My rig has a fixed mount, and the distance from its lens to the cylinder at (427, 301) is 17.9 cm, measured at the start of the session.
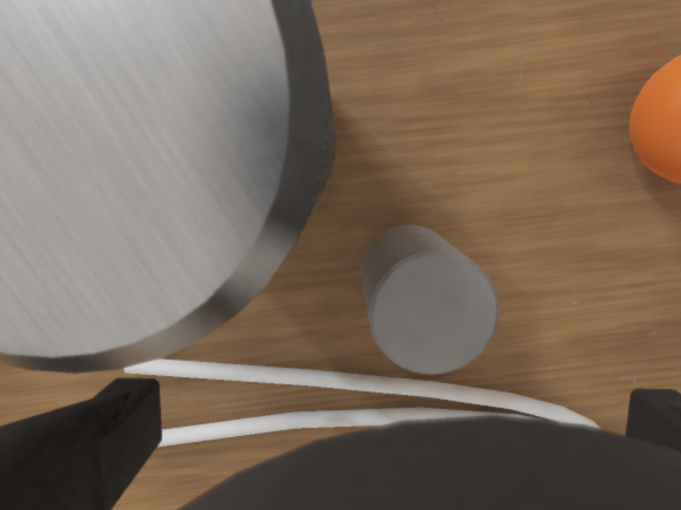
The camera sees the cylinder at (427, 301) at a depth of 17.9 cm.
